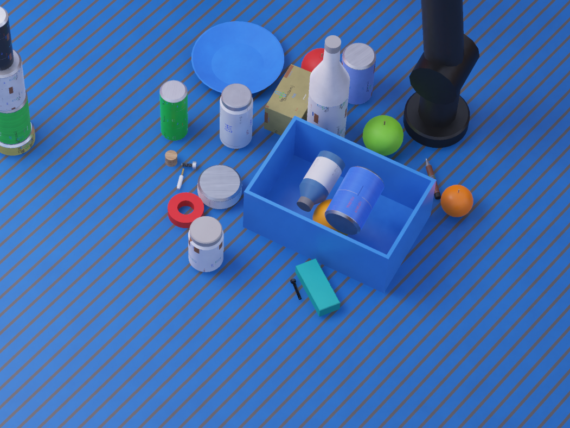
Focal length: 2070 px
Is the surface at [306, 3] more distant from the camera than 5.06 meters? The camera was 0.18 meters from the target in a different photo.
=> No
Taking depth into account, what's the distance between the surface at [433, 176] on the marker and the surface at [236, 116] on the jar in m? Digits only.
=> 0.4
